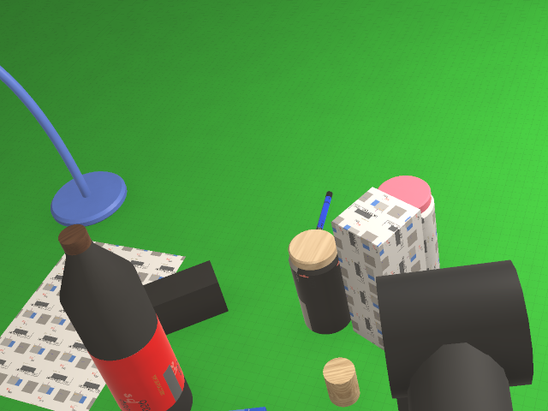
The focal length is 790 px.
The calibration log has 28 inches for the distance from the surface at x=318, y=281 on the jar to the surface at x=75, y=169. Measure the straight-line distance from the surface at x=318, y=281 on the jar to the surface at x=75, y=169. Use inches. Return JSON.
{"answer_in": 28}
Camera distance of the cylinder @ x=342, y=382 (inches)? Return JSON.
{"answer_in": 48.4}
